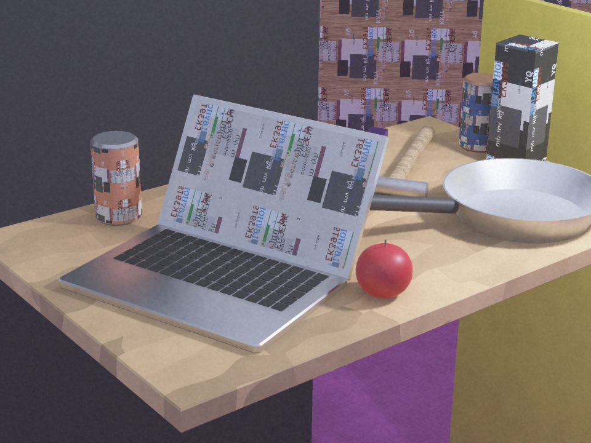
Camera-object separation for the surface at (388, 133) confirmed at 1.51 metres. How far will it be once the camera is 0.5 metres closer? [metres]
It works out to 1.01 metres.
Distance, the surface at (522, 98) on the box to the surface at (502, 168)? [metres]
I get 0.09 metres.
